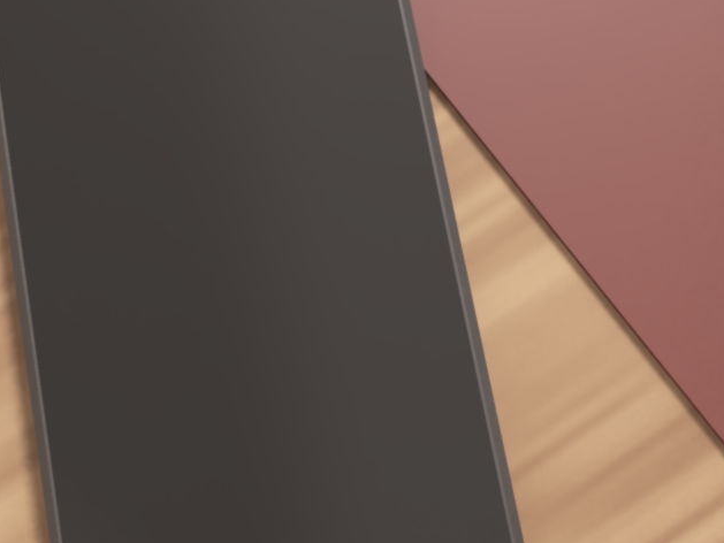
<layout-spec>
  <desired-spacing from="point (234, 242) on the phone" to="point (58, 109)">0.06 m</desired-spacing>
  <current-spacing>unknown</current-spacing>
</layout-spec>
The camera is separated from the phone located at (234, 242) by 0.29 m.
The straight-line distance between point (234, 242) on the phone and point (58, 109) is 0.04 m.
